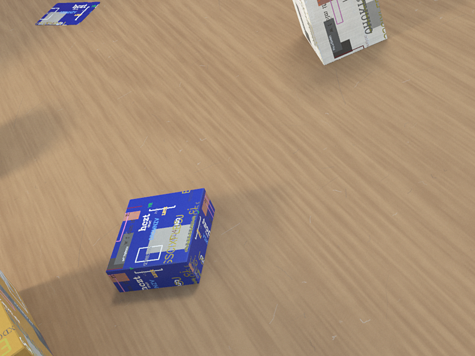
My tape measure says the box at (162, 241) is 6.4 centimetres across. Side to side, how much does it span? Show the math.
Actual size: about 6.4 cm (from the question)
No estimate is needed, so the answer is 6.4 cm.
